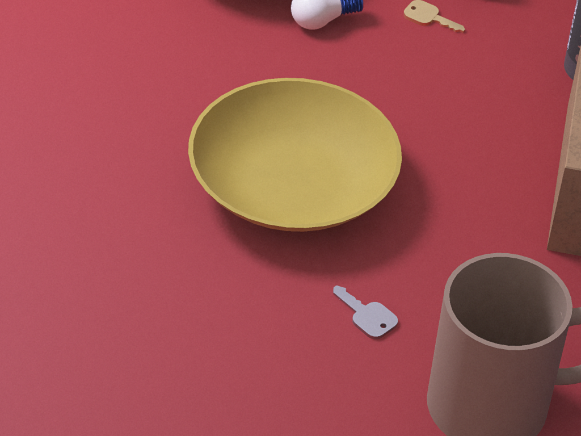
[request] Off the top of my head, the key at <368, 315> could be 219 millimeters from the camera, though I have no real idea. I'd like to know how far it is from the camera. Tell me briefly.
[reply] Maybe 1171 millimeters.
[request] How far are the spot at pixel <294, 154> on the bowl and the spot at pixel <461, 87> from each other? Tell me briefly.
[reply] The distance is about 140 millimeters.
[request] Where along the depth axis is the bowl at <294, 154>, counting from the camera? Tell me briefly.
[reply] 1264 millimeters, roughly.
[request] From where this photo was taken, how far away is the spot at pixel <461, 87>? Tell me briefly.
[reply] 1324 millimeters, roughly.
